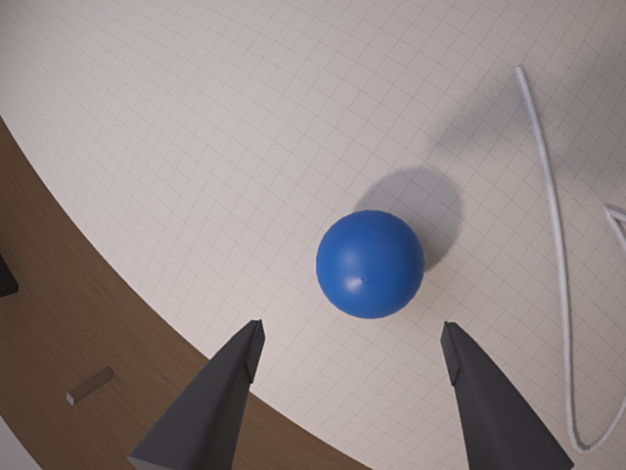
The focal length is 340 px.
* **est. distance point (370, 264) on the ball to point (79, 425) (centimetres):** 272.7
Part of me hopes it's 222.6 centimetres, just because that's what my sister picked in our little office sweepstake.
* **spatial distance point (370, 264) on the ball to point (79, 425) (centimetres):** 272.7
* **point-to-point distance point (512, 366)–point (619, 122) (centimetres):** 21.6
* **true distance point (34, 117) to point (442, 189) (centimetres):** 49.3
